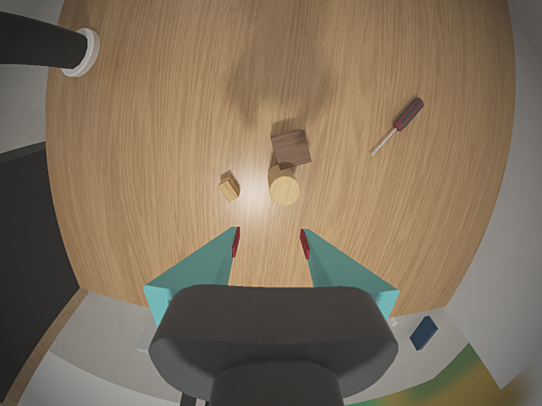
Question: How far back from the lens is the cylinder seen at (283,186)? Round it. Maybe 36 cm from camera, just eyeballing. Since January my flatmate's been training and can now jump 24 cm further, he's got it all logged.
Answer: About 26 cm.

